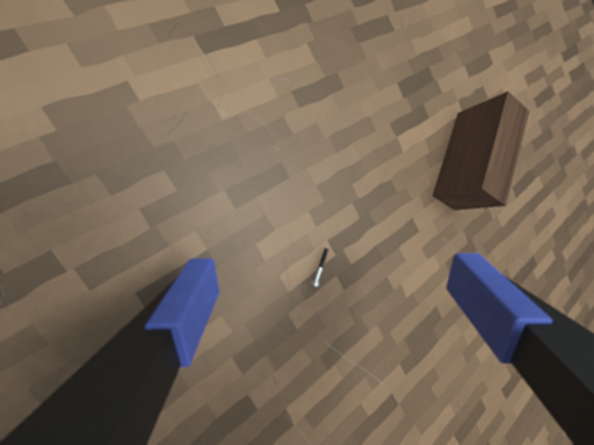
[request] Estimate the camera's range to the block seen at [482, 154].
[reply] 17.3 cm
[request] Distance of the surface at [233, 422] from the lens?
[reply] 13.7 cm
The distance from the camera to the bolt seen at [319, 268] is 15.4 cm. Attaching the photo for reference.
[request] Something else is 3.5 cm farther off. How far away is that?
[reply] 18.9 cm
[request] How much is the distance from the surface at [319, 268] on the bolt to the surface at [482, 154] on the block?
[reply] 12.2 cm
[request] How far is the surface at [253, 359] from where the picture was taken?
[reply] 14.2 cm
